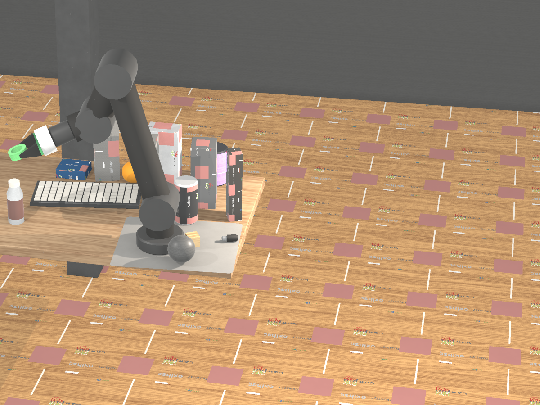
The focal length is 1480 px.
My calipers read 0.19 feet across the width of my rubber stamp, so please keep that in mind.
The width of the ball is 0.2 feet.
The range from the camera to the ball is 12.5 feet.
